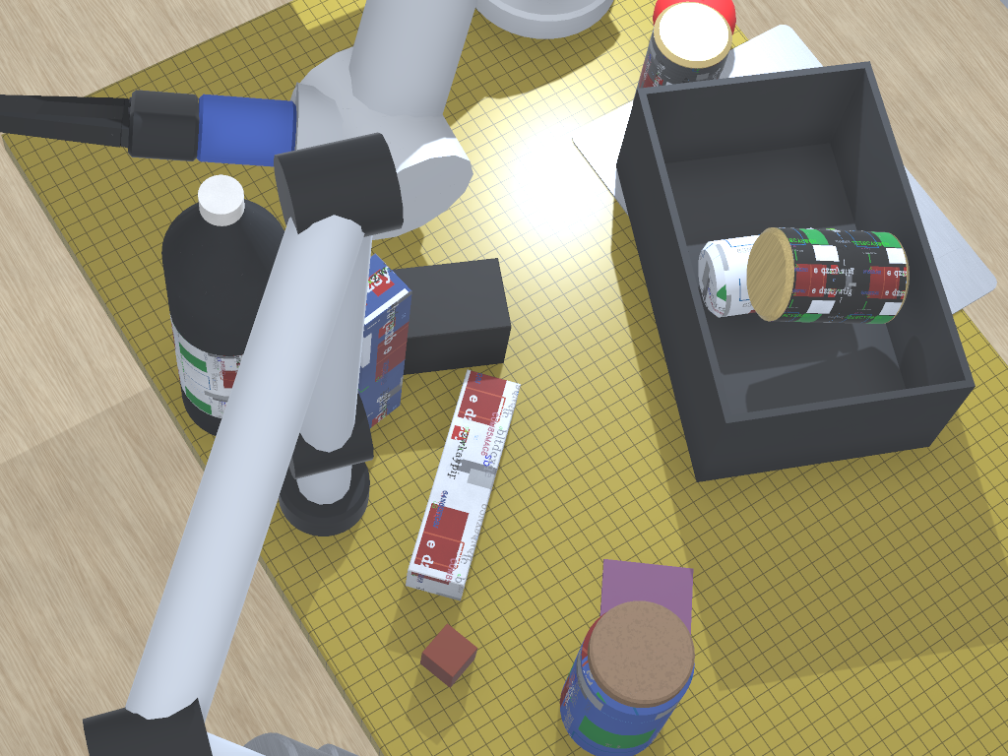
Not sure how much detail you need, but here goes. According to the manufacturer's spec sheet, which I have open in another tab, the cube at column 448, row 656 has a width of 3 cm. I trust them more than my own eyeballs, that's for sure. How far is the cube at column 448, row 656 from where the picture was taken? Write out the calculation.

Real size = 3.0 cm (as stated)
Opposite edges: (432, 642), (464, 668)
Apparent size = √((464 - 432)² + (668 - 642)²) = 41 px
Focal length ≈ 1910 px
Depth = focal length · real size / apparent size = 1910 · 3.0 / 41 = 139.8 cm
